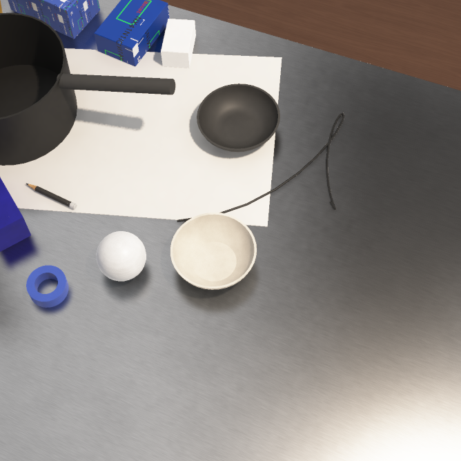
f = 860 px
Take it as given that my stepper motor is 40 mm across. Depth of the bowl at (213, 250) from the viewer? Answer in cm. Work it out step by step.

True size: about 11.3 cm
Edges: (170, 251), (256, 251)
Apparent size = 256 - 170 = 86 px
Depth = focal length * true size / apparent size = 860 * 11.3 / 86 = 113.0 cm
